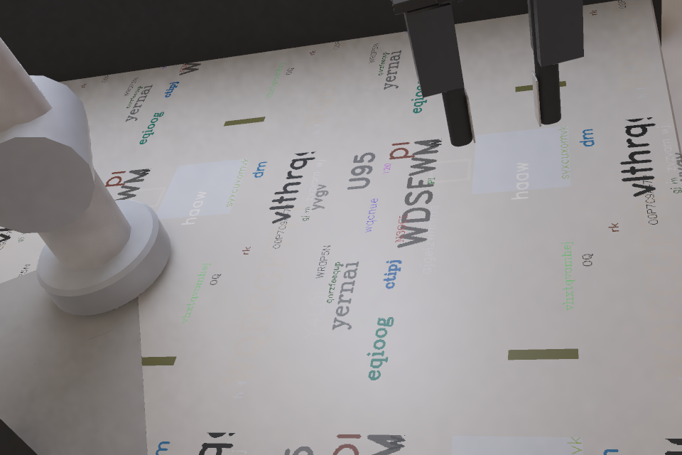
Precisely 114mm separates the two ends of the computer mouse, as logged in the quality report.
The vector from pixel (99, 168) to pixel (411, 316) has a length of 440mm.
